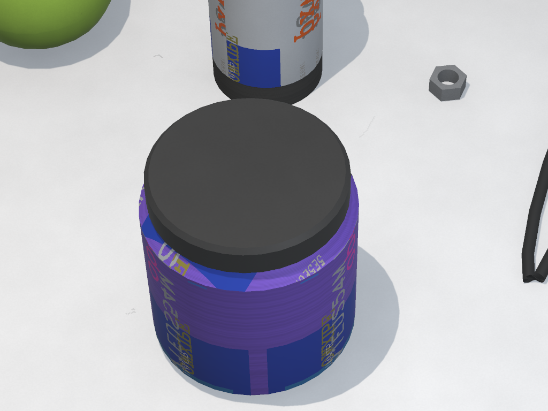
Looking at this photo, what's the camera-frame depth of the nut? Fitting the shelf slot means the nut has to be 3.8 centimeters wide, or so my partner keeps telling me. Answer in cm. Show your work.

Real span ≈ 1.8 cm
Opposite edges: (429, 82), (465, 82)
Apparent span = 465 - 429 = 36 px
Focal length ≈ 1560 px
Distance from the camera = focal length * real span / apparent span = 1560 * 1.8 / 36 = 78.0 cm
